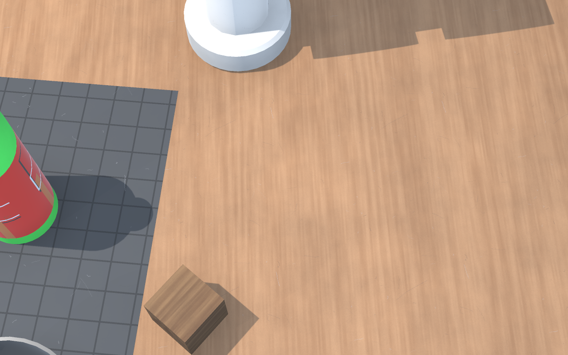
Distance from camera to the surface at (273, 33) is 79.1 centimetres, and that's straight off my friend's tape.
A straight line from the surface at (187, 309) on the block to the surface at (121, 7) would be 35.6 centimetres long.
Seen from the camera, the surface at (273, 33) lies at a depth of 79.1 centimetres.
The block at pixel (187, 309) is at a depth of 66.3 centimetres.
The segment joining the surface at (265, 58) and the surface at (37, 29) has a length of 24.6 centimetres.
